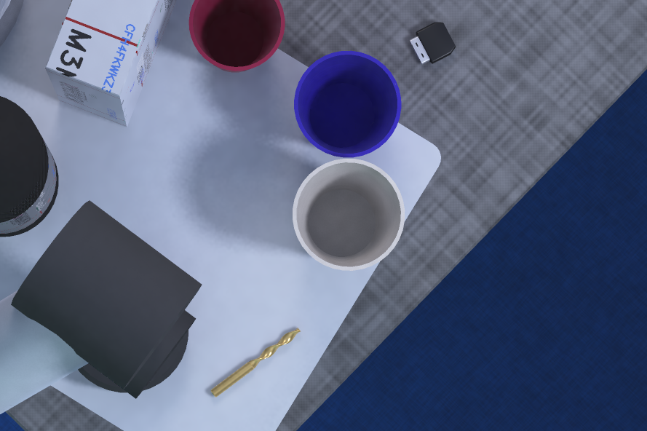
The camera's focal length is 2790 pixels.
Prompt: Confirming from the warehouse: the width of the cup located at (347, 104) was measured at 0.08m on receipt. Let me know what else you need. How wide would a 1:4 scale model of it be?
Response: 0.02m.

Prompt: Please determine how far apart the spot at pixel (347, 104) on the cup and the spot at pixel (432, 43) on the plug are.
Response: 0.08m.

